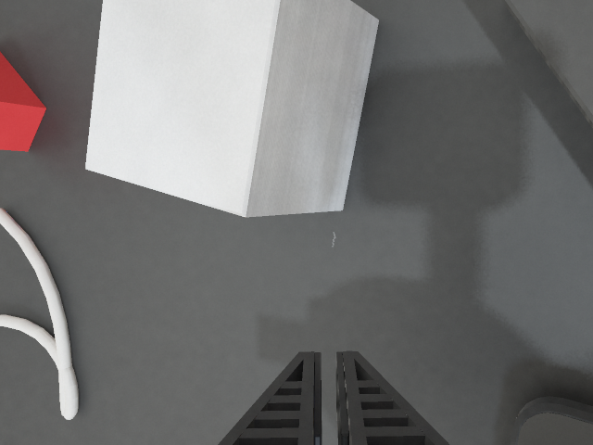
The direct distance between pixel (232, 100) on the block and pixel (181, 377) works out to 13.3 cm.
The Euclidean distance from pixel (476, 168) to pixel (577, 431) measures 7.3 cm.
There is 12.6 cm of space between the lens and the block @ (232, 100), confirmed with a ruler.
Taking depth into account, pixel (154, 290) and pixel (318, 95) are 12.2 cm apart.
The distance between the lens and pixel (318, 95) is 14 cm.
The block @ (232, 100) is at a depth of 12.6 cm.
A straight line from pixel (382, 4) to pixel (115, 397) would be 19.9 cm long.
